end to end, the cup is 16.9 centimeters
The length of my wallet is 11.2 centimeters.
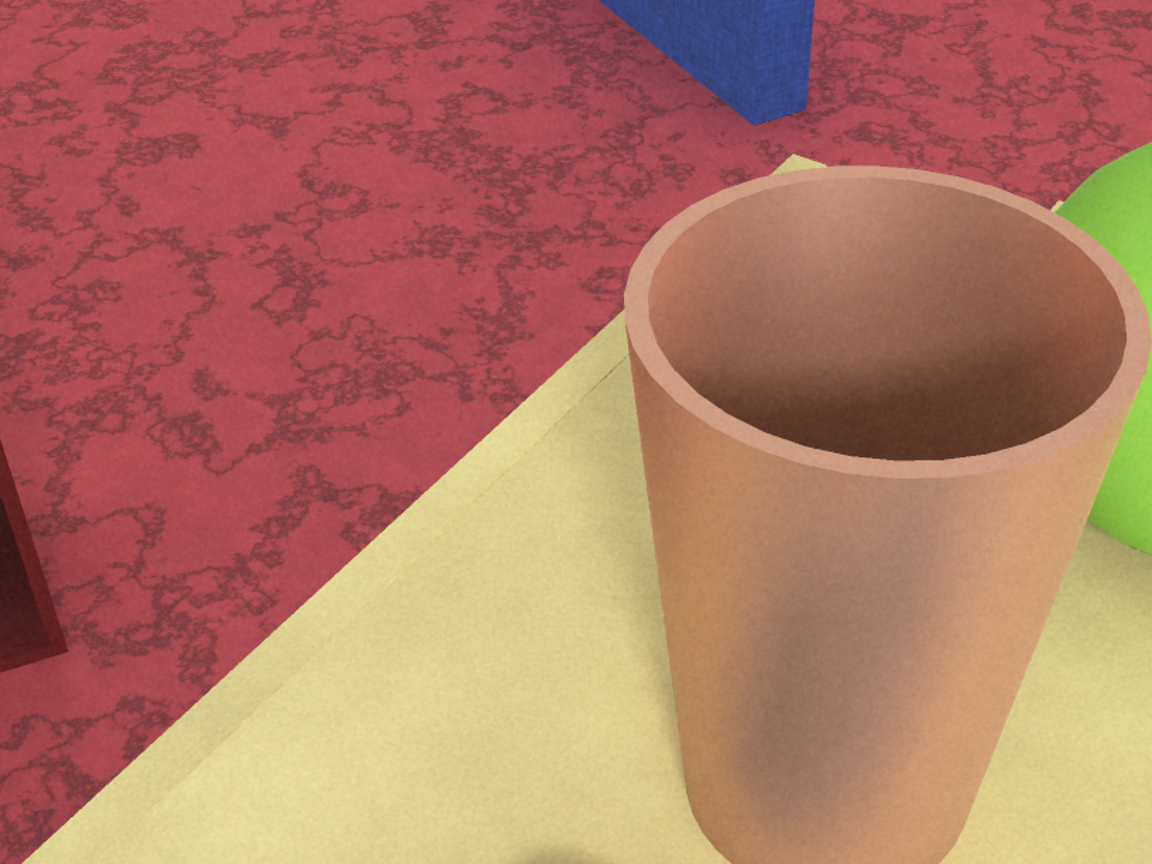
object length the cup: 16.9 centimeters
